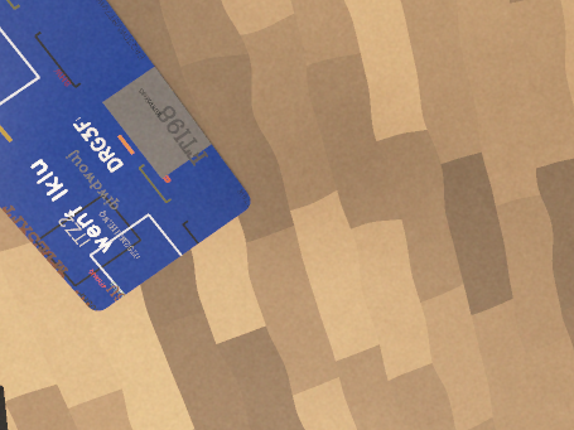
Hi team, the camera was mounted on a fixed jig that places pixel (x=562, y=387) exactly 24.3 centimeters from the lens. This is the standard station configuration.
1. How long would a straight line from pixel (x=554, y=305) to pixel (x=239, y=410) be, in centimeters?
about 10.7 centimeters
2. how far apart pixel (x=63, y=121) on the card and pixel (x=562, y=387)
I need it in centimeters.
about 17.9 centimeters
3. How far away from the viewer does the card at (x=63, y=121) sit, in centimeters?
about 19.3 centimeters
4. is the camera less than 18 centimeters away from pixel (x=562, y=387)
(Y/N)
N
